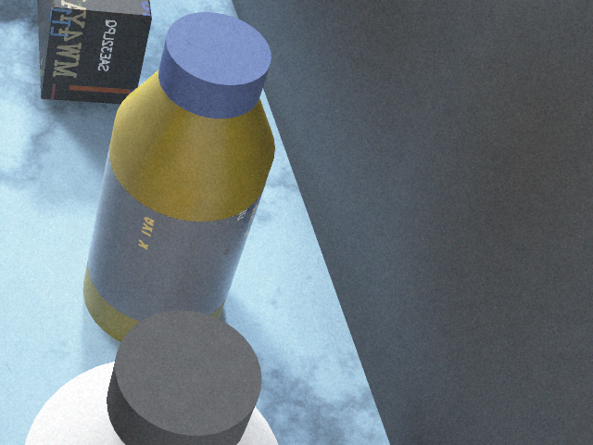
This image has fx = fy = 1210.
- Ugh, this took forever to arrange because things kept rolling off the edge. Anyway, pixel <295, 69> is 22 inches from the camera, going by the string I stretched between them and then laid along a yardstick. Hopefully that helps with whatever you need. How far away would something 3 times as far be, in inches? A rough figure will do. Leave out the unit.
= 66
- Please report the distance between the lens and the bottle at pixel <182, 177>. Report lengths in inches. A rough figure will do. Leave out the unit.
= 16
